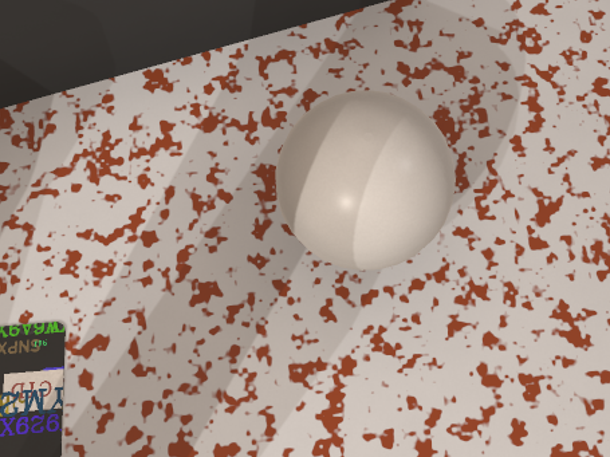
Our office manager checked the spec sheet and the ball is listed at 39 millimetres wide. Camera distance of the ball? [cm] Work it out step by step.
Physical span ≈ 3.9 cm (your figure)
Edge pixels: (301, 242), (428, 116)
Span in pixels = sqrt((428 - 301)^2 + (242 - 116)^2) = 179 px
Focal length ≈ 1030 px
Depth = focal length * physical span / span in pixels = 1030 * 3.9 / 179 = 22.4 cm
